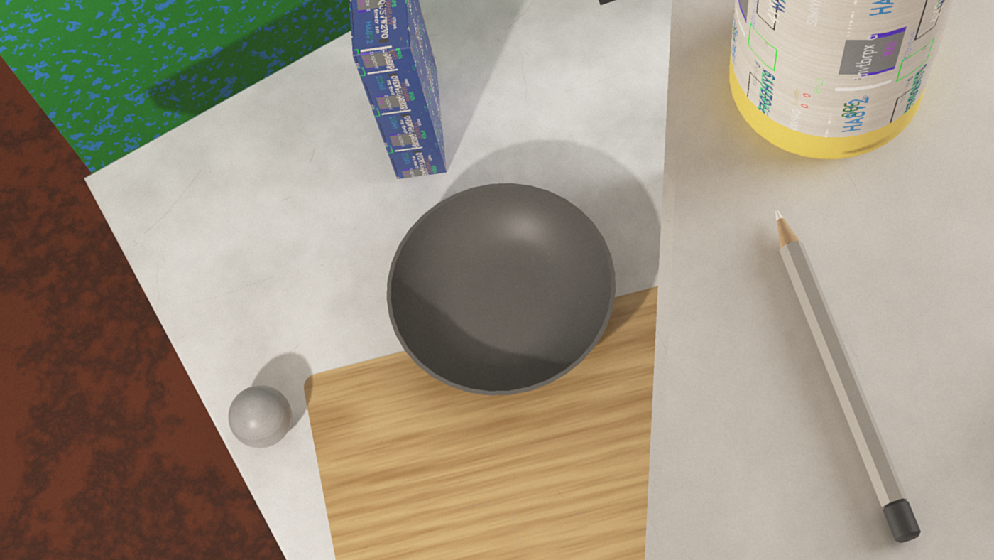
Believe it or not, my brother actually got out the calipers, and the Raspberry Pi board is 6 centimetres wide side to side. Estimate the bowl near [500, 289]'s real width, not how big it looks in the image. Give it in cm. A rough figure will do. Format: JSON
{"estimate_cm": 16}
